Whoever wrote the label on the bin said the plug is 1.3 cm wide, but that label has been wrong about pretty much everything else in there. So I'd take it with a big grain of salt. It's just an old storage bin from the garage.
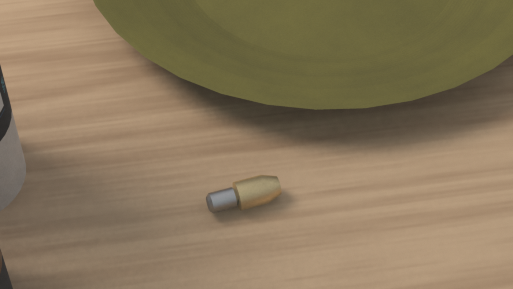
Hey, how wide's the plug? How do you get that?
Distance ≈ 51.8 cm
Endpoints: (239, 180), (247, 208)
Size in pixels = √((247 − 239)² + (208 − 180)²) = 29 px
Focal length ≈ 1130 px
Actual size = distance × size in pixels / focal length = 51.8 × 29 / 1130 = 1.3 cm
